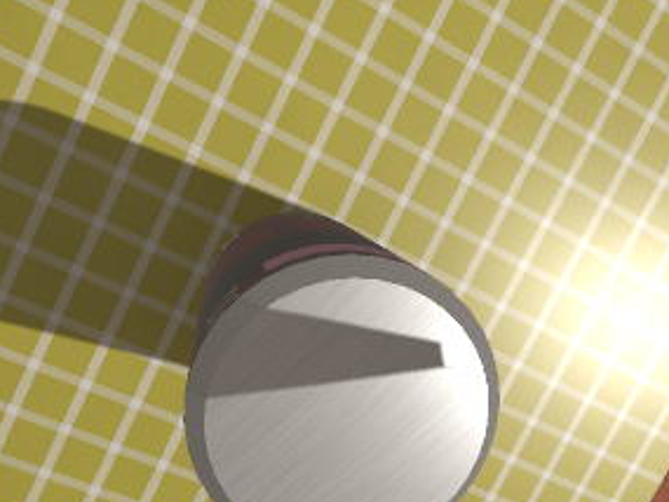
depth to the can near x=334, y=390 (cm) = 14.1
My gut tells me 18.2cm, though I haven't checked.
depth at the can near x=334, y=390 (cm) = 14.1
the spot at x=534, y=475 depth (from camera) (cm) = 28.5
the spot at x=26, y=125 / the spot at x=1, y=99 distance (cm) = 1
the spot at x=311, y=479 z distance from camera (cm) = 14.3
